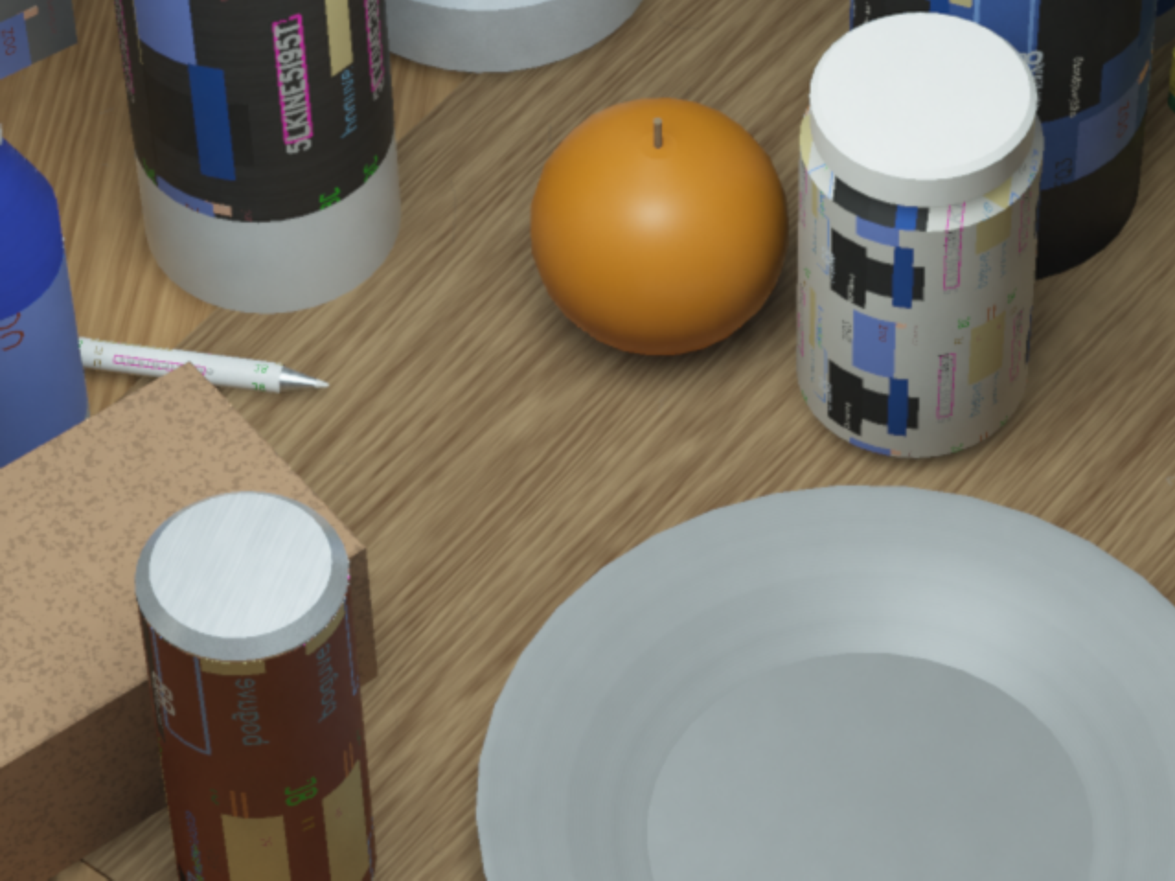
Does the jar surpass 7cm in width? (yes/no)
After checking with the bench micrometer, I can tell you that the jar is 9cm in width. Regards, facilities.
yes
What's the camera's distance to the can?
173cm
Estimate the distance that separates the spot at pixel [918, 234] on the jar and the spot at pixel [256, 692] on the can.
32cm
